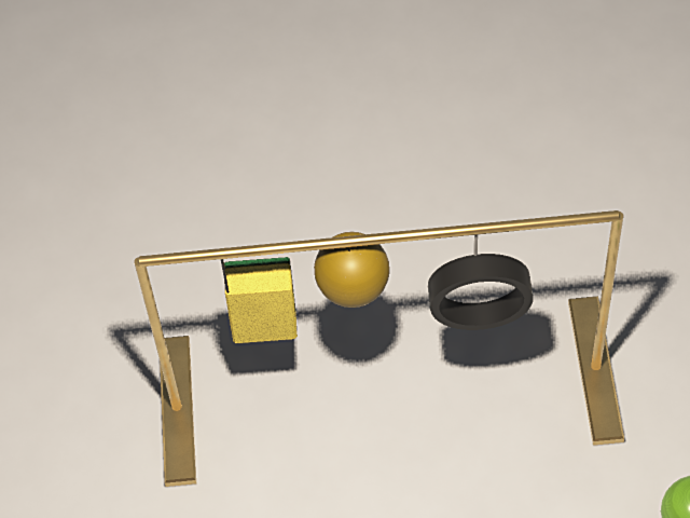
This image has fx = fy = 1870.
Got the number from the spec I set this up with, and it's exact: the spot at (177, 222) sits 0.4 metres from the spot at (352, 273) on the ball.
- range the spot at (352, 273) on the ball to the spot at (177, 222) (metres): 0.4
